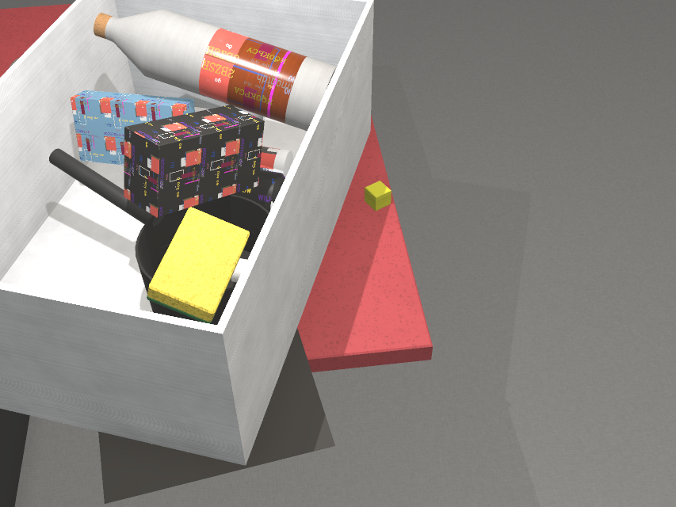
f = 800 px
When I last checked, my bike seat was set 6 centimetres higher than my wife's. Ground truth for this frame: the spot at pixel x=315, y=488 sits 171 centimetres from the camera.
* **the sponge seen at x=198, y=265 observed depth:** 86 centimetres
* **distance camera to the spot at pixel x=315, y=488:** 171 centimetres
